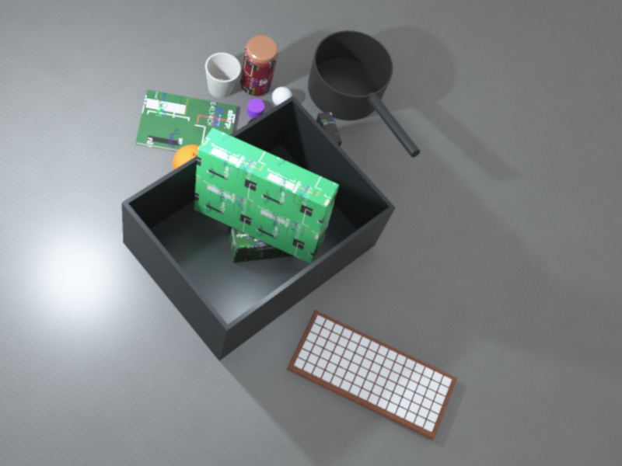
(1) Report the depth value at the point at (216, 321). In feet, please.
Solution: About 5.2 feet.
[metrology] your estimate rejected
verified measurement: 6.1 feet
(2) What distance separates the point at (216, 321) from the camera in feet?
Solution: 6.1 feet.
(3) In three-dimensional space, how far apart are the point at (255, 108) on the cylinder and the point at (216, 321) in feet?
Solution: About 2.1 feet.
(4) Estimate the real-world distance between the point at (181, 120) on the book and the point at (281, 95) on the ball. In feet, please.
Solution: About 0.8 feet.
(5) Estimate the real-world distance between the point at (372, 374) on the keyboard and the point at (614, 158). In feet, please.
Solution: About 3 feet.
